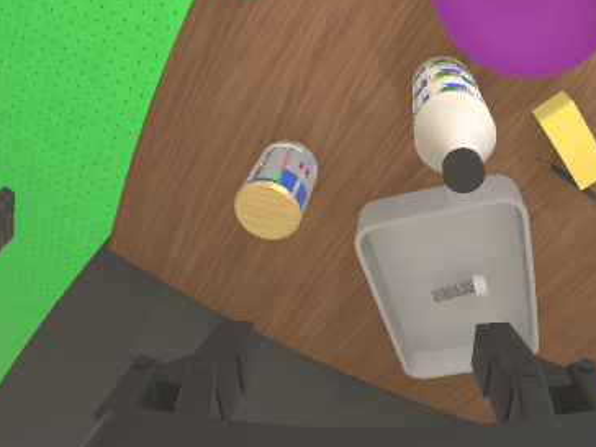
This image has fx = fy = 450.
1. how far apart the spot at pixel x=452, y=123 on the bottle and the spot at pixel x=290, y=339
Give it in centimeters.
53.6
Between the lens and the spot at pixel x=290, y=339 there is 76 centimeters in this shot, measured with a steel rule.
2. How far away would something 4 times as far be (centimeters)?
304
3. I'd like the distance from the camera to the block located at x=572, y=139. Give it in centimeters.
42.3
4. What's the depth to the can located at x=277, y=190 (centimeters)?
45.7
